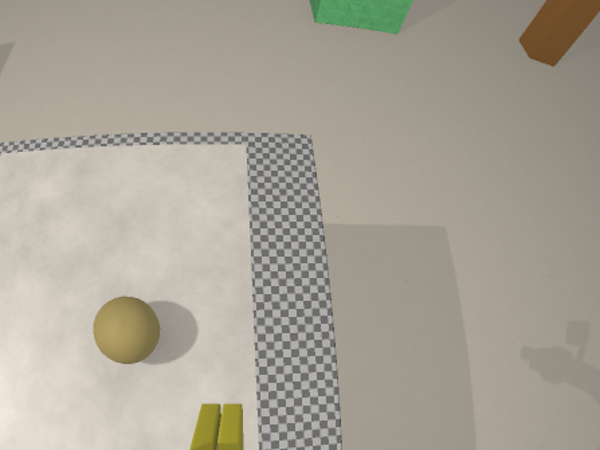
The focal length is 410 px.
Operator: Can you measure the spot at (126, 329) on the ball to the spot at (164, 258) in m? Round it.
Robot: Straight line: 0.12 m.
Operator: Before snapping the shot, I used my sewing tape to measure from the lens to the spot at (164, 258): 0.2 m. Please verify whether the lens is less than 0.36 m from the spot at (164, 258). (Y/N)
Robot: Y
